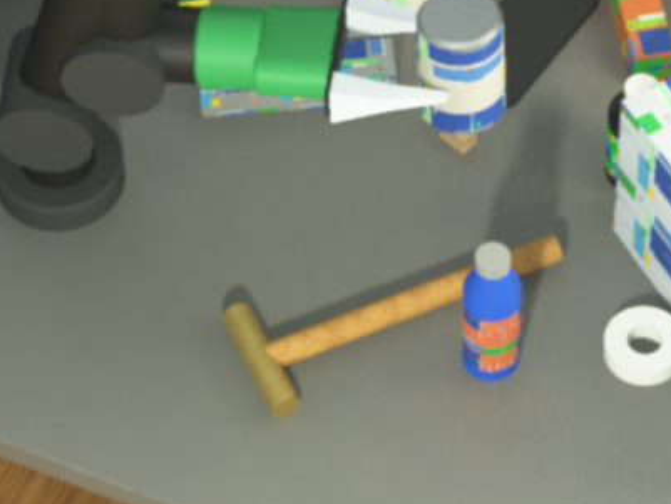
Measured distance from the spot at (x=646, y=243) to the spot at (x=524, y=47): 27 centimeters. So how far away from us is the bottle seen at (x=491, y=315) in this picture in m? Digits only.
3.82
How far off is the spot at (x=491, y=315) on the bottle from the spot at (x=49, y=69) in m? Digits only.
0.43
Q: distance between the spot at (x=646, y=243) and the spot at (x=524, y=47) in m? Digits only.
0.27
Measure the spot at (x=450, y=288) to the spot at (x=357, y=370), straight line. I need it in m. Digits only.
0.11
